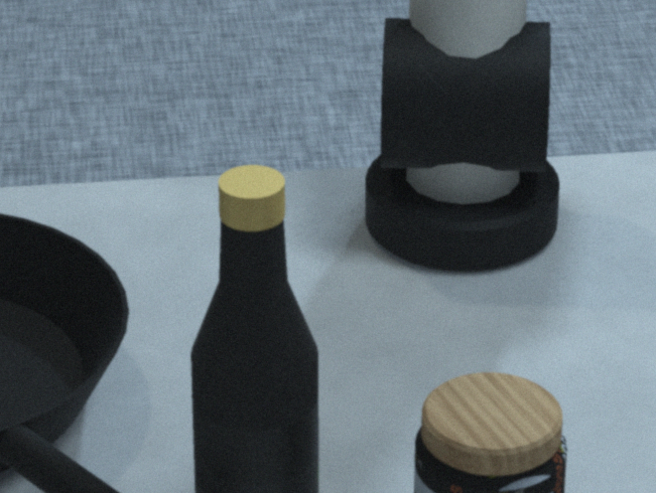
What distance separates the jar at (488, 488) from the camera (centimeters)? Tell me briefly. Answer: Looks like 115.9 cm.
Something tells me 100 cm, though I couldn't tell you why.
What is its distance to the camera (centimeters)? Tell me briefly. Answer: Approximately 115.9 cm.
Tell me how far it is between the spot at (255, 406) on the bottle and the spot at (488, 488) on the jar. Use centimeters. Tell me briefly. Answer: That's roughly 11.3 cm.
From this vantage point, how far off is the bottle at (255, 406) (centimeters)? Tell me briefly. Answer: Estimated at 116.8 cm.
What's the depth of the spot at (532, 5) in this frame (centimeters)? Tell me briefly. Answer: About 358 cm.
